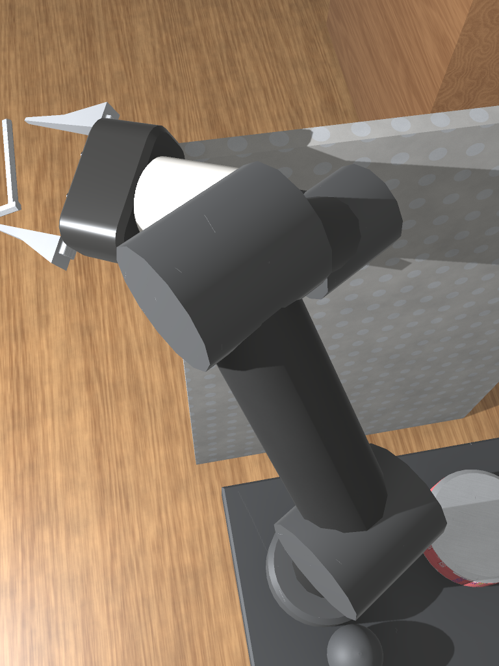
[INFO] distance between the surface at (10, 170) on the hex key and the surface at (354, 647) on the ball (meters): 0.454
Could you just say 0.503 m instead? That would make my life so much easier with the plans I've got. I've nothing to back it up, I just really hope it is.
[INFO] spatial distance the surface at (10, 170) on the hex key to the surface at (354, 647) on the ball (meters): 0.454
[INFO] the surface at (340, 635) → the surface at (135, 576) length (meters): 0.888
